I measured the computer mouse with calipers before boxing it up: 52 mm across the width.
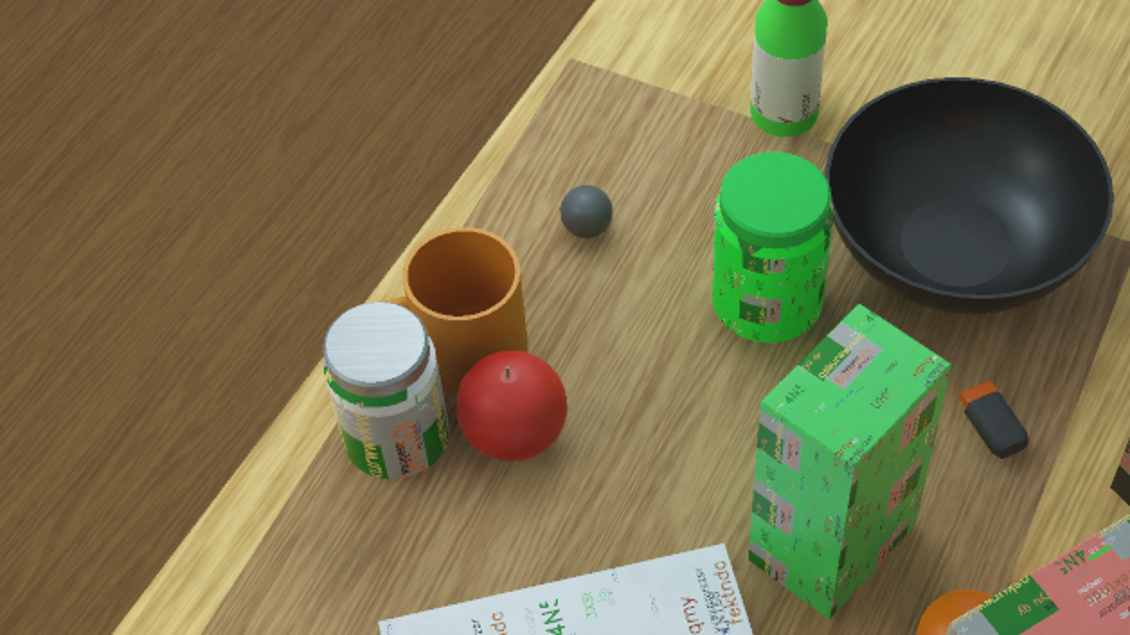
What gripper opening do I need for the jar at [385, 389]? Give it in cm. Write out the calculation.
Depth ≈ 110.9 cm
Edge pixels: (333, 403), (440, 377)
Apparent size = √((440 − 333)² + (403 − 377)²) = 110 px
Focal length ≈ 1850 px
True size = depth × apparent size ÷ focal length = 110.9 × 110 ÷ 1850 = 6.6 cm
